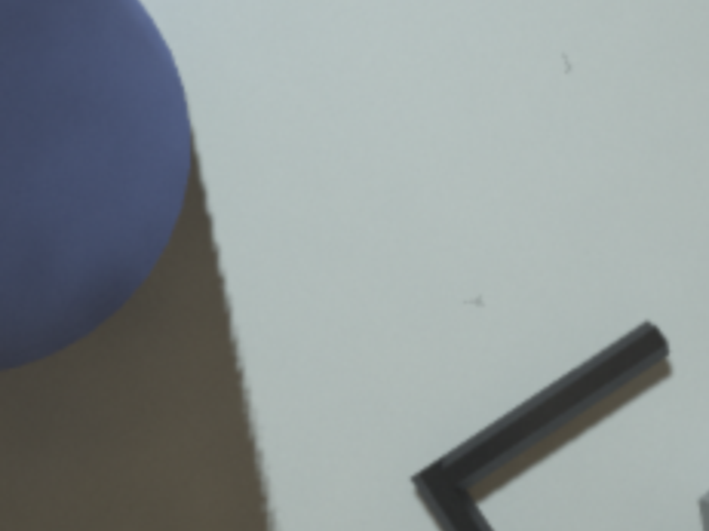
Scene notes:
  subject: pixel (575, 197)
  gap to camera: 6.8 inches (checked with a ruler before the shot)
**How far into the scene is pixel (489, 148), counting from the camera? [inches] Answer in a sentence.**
The camera is 6.9 inches from pixel (489, 148).

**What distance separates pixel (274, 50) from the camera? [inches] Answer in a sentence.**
The camera is 7.2 inches from pixel (274, 50).

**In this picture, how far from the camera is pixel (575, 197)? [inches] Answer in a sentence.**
That's 6.8 inches.

